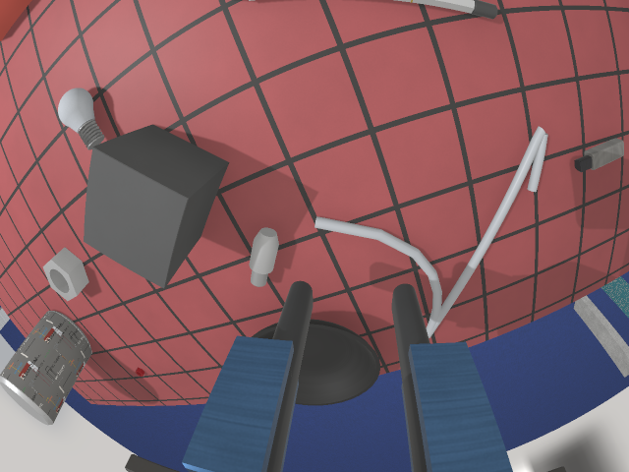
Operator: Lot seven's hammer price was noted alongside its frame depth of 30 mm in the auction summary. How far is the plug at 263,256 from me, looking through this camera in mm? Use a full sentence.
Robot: In camera coordinates, the plug at 263,256 has a depth of 174 mm.
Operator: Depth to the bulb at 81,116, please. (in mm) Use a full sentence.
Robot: The bulb at 81,116 sits 133 mm from the camera.
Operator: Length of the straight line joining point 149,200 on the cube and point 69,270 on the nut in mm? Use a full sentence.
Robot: The direct distance between point 149,200 on the cube and point 69,270 on the nut works out to 160 mm.
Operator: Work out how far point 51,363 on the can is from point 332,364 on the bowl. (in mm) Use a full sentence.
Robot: The straight-line distance between point 51,363 on the can and point 332,364 on the bowl is 283 mm.
